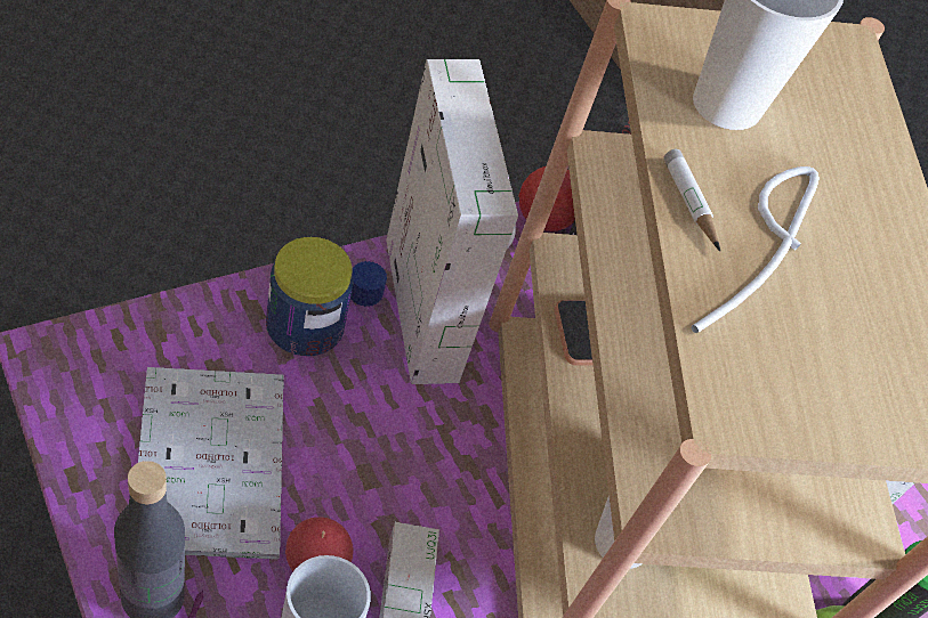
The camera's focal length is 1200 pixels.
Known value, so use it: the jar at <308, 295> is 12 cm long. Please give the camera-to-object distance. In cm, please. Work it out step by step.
Real span = 12.0 cm (given)
Opposite edges: (297, 353), (319, 239)
Span in pixels = sqrt((319 - 297)^2 + (353 - 239)^2) = 116 px
Distance = focal length * real span / span in pixels = 1200 * 12.0 / 116 = 124.1 cm
